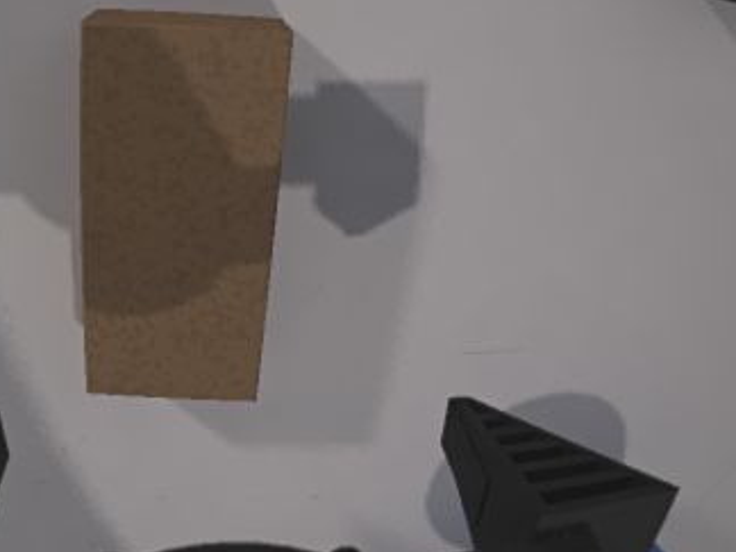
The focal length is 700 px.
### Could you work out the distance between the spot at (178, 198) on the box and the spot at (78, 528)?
15.4cm

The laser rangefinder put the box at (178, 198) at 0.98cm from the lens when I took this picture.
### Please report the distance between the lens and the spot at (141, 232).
16.3cm

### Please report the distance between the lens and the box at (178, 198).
That 0.98cm doesn't fit this picture. I'd estimate 16.1cm.

